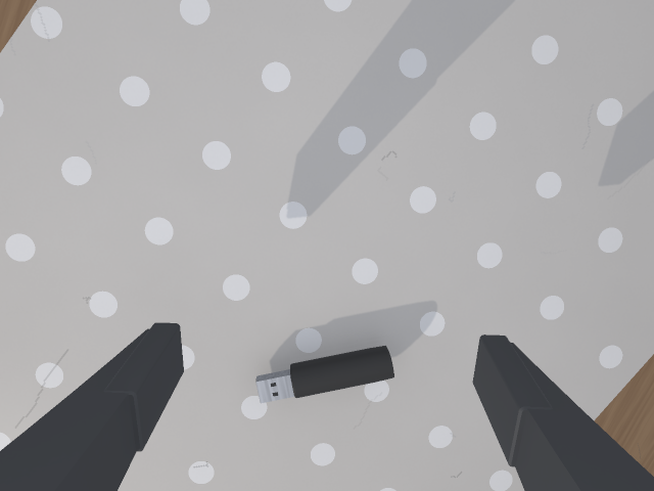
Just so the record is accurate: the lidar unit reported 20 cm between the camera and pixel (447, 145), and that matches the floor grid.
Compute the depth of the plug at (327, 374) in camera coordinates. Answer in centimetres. 19.6
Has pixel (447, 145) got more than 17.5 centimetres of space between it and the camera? Yes.
